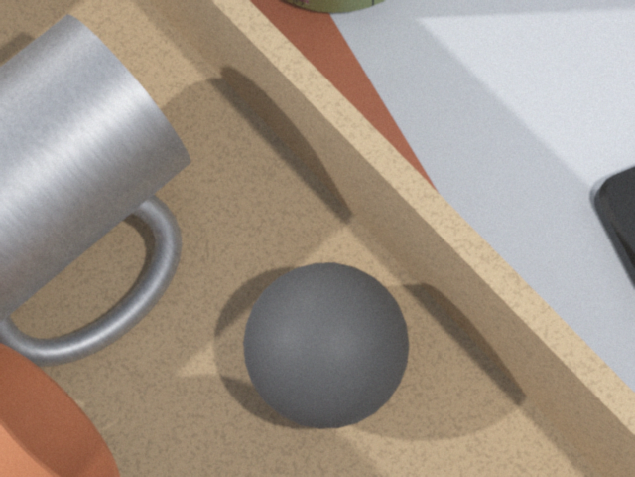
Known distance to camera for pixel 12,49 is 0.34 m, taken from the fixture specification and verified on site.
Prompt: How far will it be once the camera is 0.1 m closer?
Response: 0.24 m

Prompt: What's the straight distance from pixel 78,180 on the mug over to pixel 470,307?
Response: Around 0.109 m

